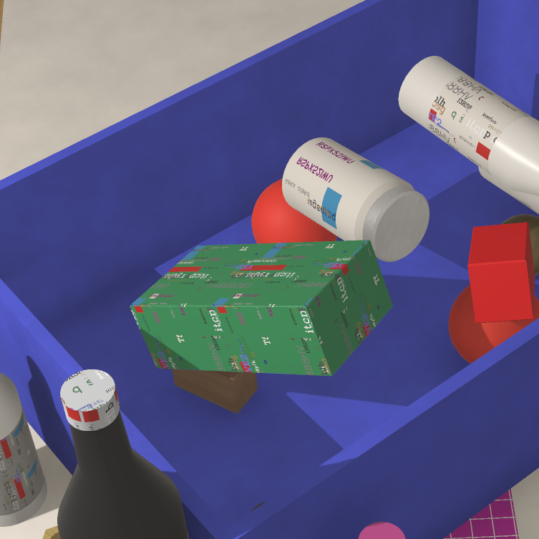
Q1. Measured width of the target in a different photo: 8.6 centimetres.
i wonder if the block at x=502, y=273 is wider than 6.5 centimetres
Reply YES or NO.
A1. NO.

